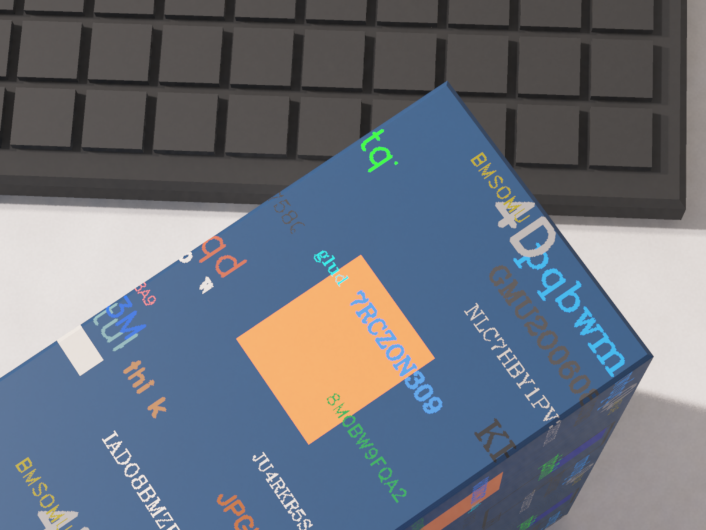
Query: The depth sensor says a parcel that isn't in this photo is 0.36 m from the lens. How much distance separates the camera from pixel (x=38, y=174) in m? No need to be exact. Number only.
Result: 0.49
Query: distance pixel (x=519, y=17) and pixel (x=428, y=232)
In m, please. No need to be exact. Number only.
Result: 0.21
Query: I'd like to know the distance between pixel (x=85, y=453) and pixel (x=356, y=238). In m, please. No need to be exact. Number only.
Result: 0.05
